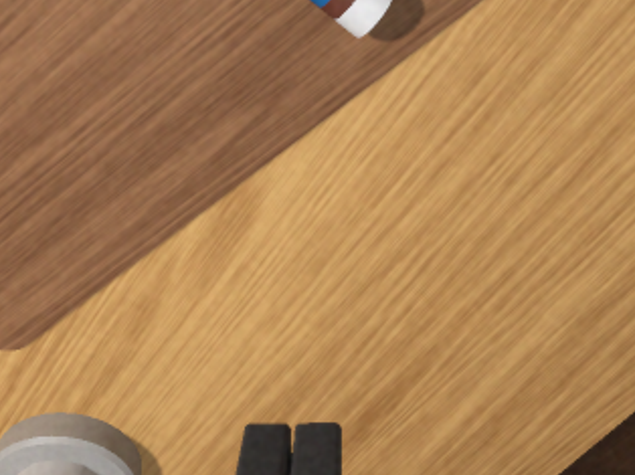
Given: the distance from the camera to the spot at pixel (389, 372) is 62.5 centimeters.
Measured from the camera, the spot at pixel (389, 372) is 62.5 centimeters away.
